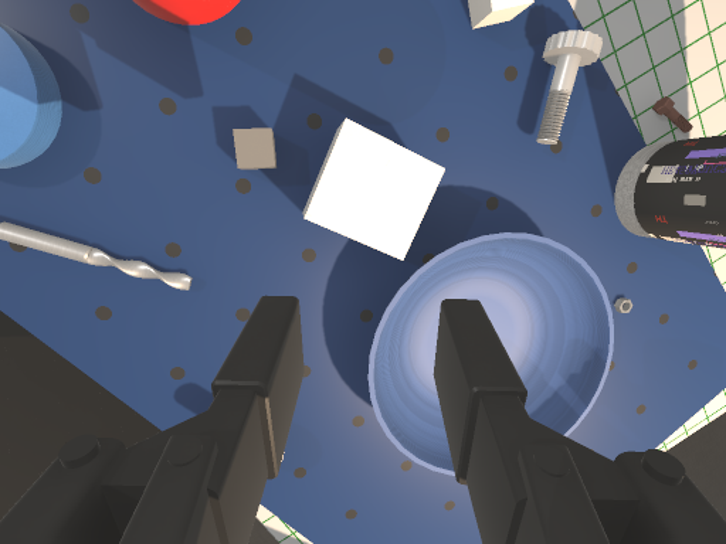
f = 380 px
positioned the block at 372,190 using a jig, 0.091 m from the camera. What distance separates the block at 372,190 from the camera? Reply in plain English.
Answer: Using the given value, 0.091 m.
